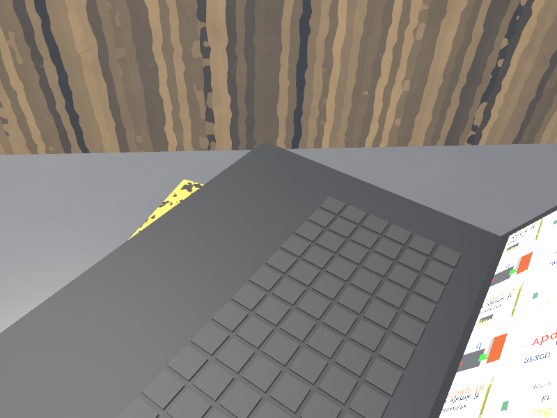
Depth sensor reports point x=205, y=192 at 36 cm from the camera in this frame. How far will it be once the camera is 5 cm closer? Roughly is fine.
31 cm.
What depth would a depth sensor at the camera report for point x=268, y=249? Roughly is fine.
31 cm.
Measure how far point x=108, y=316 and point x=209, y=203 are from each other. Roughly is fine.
12 cm.
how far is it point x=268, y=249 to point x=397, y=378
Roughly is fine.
12 cm.
